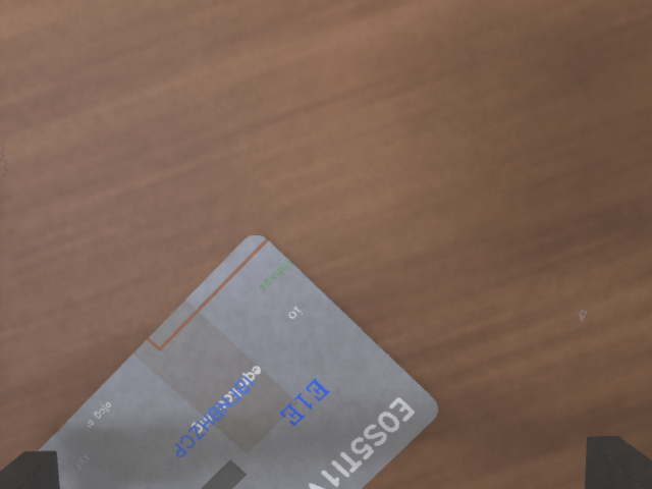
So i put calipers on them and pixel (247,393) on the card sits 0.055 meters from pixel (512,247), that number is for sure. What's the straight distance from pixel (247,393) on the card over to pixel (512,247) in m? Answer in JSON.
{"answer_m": 0.055}

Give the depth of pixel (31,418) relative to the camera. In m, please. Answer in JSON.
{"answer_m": 0.093}

